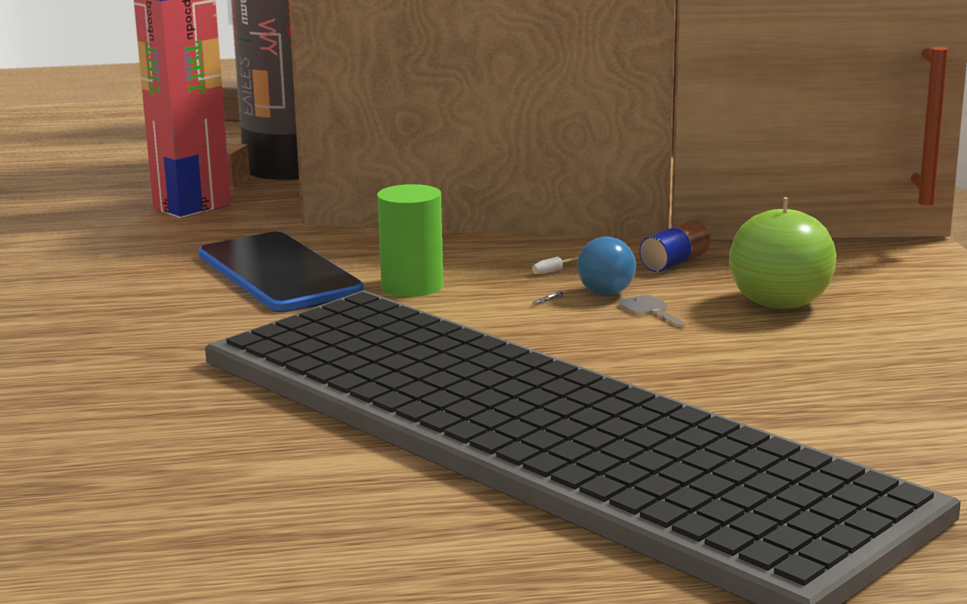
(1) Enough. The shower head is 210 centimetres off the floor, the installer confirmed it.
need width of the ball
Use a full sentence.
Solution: The span of the ball from edge to edge is 3.9 centimetres.
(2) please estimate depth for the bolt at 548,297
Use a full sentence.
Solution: The range from the camera to the bolt at 548,297 is 105.6 centimetres.
